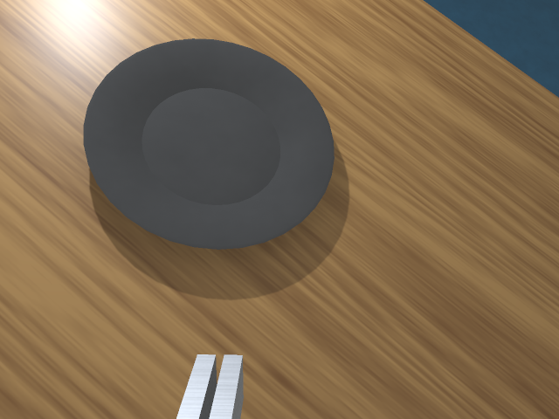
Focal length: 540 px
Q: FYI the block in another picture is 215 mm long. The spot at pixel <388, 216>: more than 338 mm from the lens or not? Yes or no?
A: Yes
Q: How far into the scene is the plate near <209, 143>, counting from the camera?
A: About 452 mm
